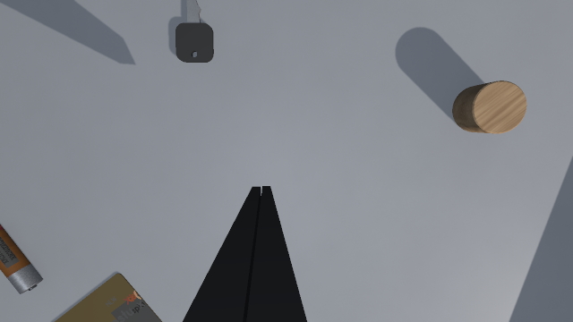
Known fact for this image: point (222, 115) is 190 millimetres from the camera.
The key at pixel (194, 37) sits 182 millimetres from the camera.
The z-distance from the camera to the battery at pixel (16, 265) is 199 millimetres.
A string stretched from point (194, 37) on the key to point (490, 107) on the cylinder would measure 170 millimetres.
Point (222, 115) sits 190 millimetres from the camera.
